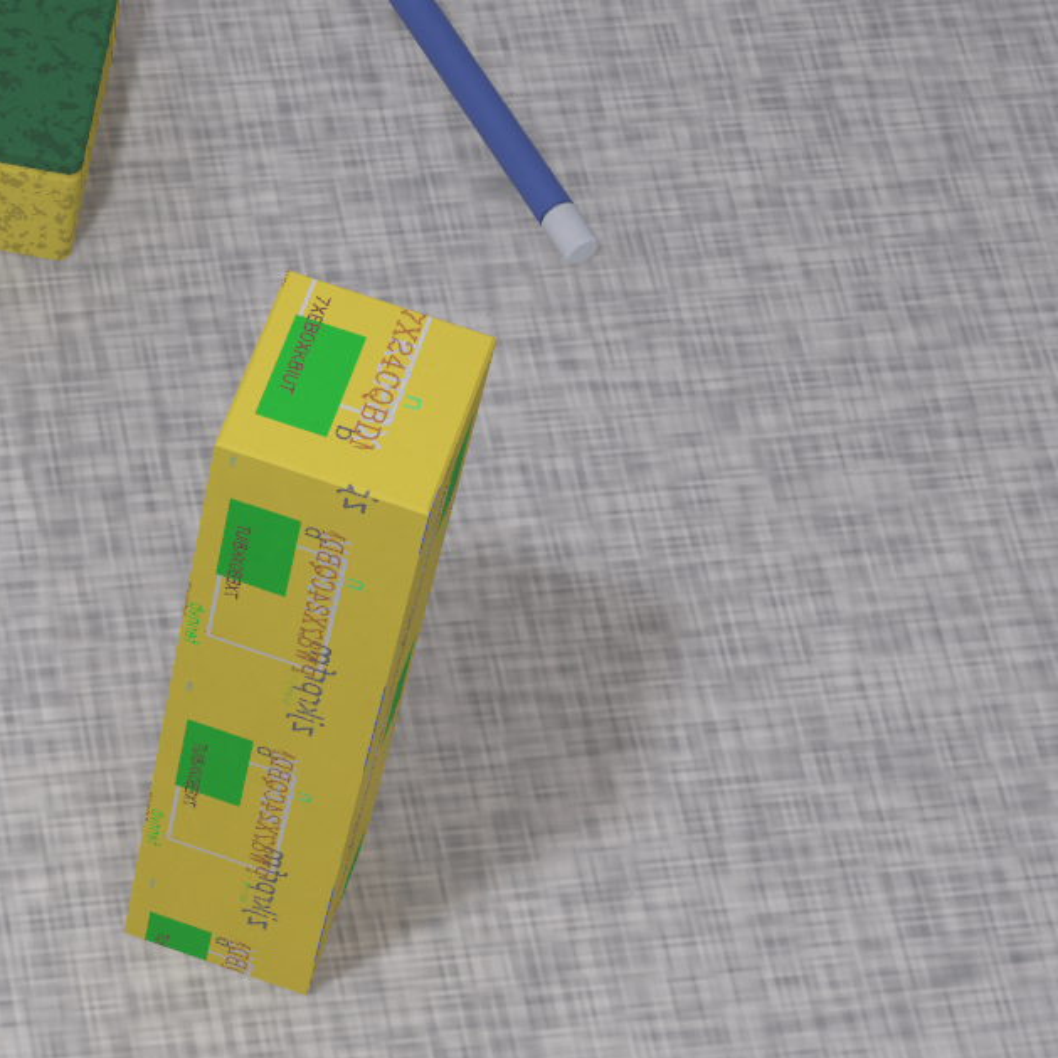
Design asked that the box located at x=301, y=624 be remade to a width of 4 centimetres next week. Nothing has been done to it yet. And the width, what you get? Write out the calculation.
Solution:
Distance ~ 95.9 cm
Endpoints: (186, 603), (410, 662)
Span in pixels = sqrt((410 - 186)**2 + (662 - 603)**2) = 232 px
Focal length ~ 4660 px
Actual span = distance * span in pixels / focal length = 95.9 * 232 / 4660 = 4.8 cm
